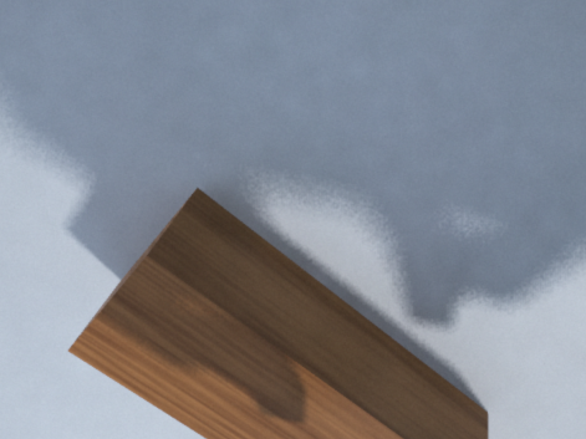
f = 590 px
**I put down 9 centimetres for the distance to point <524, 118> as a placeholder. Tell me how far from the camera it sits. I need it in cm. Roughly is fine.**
Measured from the camera, point <524, 118> is 10 centimetres away.

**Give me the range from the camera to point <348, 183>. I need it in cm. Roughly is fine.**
The camera is separated from point <348, 183> by 12 centimetres.

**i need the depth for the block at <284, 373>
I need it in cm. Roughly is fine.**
The z-distance from the camera to the block at <284, 373> is 12 centimetres.

